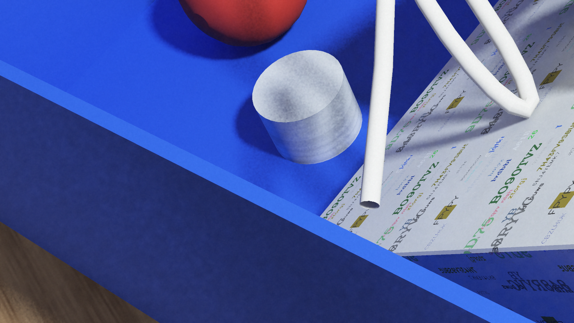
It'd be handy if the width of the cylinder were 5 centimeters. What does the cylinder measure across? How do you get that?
Distance from the camera: about 51.3 cm
Endpoints: (266, 128), (349, 86)
Apparent span = sqrt((349 - 266)^2 + (128 - 86)^2) = 93 px
Focal length: about 1190 px
Physical span = distance from the camera * apparent span / focal length = 51.3 * 93 / 1190 = 4.0 cm
